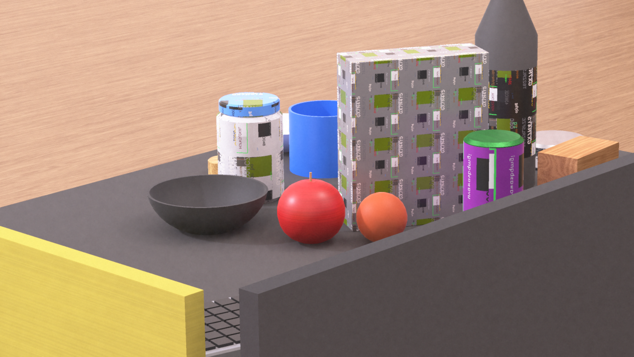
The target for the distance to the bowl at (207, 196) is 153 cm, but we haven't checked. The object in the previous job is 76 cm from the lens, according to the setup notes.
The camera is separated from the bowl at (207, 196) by 220 cm.
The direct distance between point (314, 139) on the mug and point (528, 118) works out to 27 cm.
